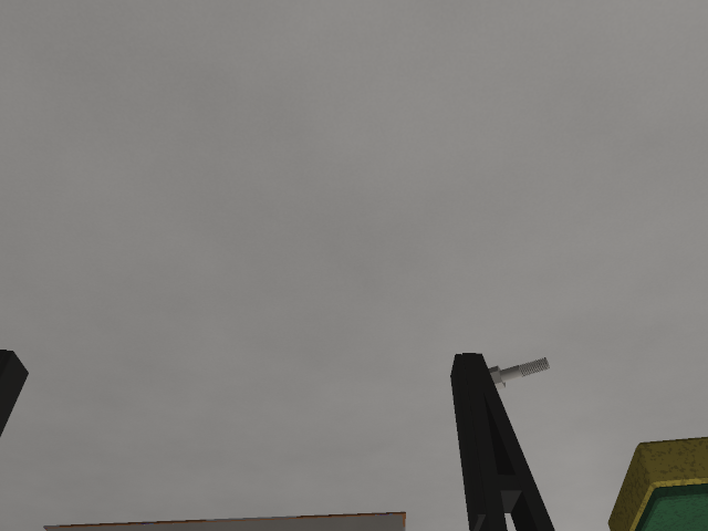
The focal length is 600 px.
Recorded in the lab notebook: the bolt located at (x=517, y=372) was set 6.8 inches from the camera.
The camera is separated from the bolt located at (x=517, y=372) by 6.8 inches.
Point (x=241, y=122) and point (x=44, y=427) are 5.5 inches apart.
